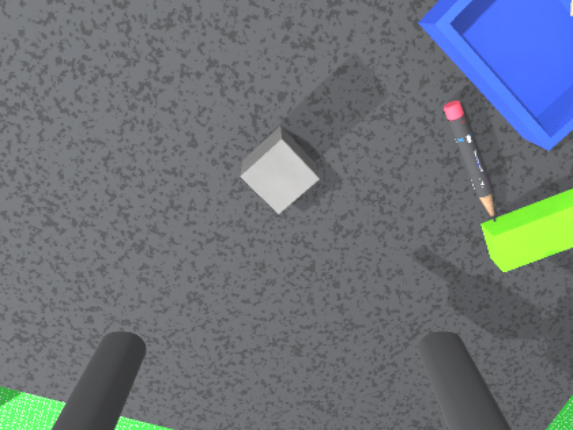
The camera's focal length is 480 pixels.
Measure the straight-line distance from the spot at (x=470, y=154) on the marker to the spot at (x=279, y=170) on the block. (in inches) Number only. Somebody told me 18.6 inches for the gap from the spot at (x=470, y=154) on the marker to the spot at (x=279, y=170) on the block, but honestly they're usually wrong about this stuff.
6.8
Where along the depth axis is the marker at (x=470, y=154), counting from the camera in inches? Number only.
16.7
